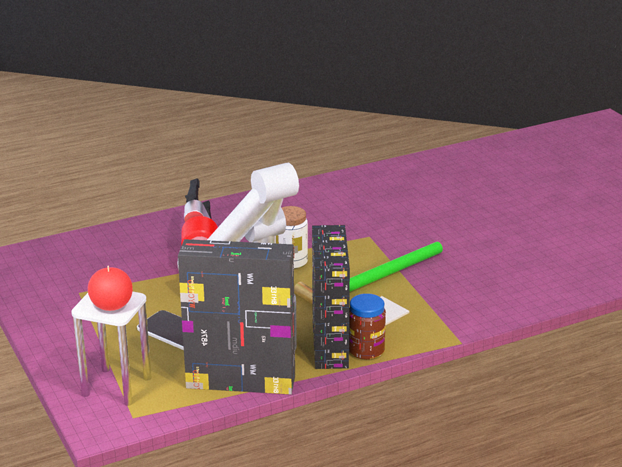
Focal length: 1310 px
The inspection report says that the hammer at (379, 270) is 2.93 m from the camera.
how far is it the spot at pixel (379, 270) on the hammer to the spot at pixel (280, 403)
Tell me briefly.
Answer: I get 0.5 m.
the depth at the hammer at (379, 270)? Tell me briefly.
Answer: 2.93 m from the camera.
